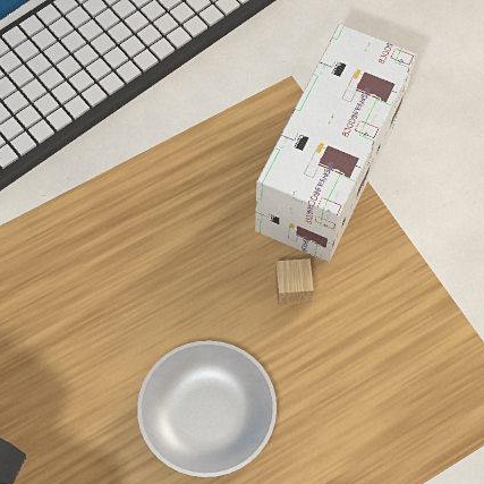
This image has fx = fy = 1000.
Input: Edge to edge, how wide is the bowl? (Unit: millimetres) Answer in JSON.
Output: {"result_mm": 107}
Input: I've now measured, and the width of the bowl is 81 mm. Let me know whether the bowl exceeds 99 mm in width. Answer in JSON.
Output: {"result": false}
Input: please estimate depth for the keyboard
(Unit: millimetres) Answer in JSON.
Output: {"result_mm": 673}
